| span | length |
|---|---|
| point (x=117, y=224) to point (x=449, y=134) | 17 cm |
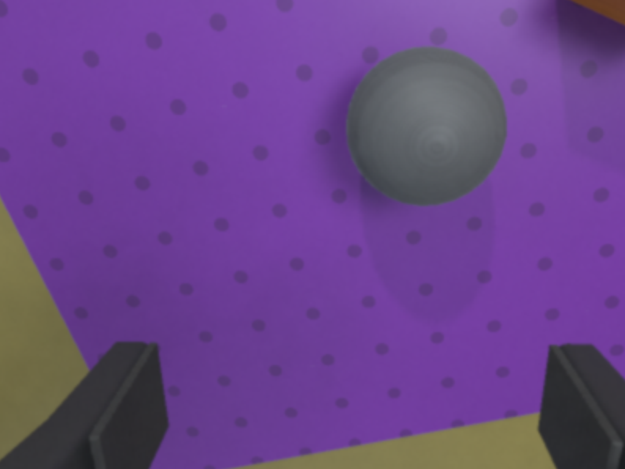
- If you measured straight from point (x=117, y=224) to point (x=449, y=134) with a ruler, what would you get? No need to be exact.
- 17 cm
